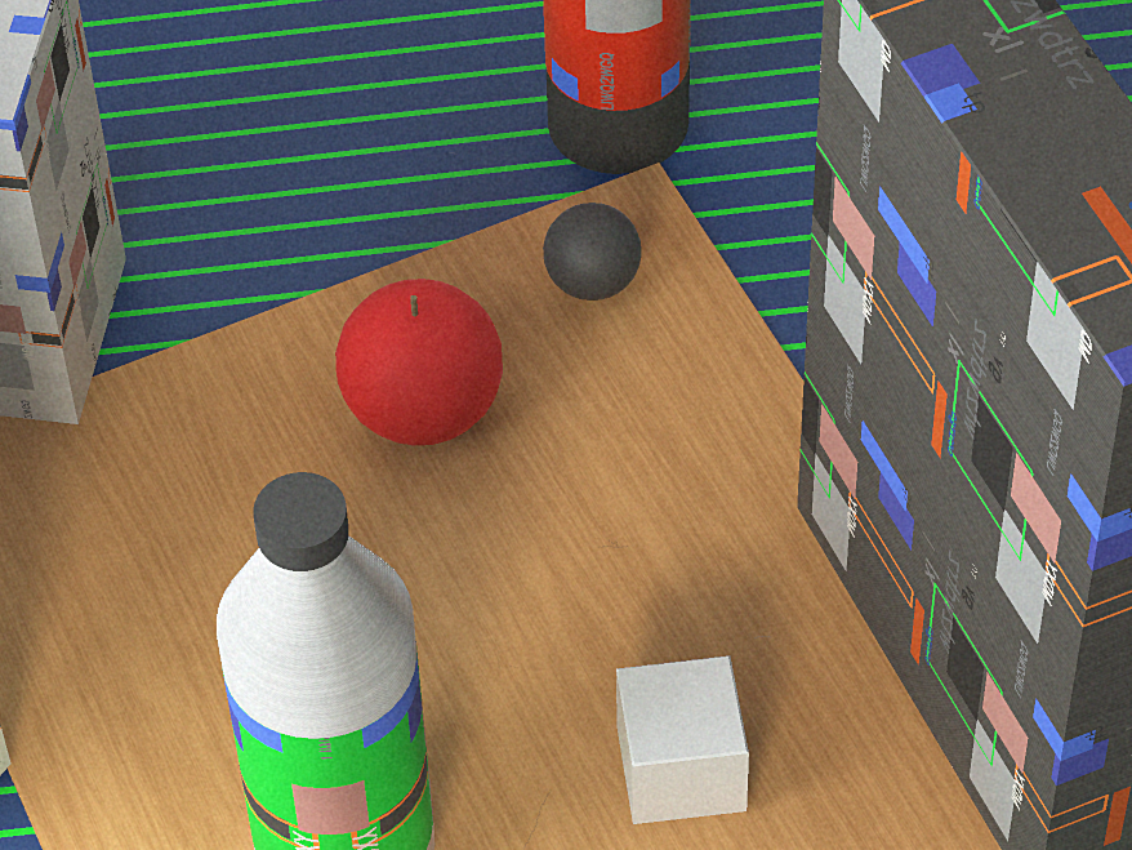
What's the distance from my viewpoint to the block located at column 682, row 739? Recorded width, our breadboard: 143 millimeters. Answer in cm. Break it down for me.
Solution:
Real size ≈ 4.5 cm
Edge pixels: (620, 746), (745, 732)
Apparent size = √((745 - 620)² + (746 - 732)²) = 126 px
Focal length ≈ 3560 px
Distance from the camera = focal length × real size / apparent size = 3560 × 4.5 / 126 = 127.1 cm
